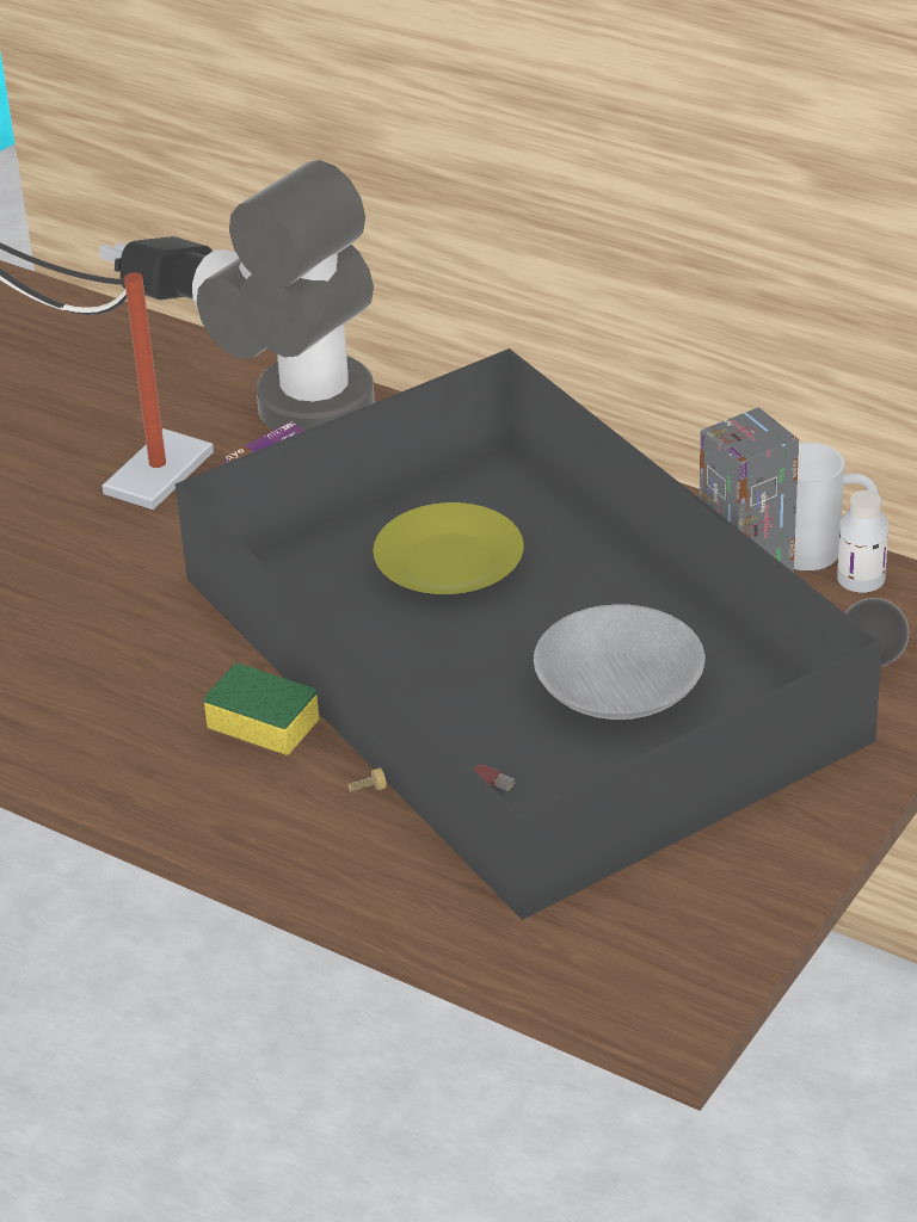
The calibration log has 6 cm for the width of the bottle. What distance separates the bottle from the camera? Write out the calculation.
Real span: about 6.0 cm (given)
Edge pixels: (840, 539), (886, 542)
Span in pixels = sqrt((886 - 840)^2 + (542 - 539)^2) = 46 px
Focal length: about 2880 px
Depth = focal length * real span / span in pixels = 2880 * 6.0 / 46 = 375.7 cm
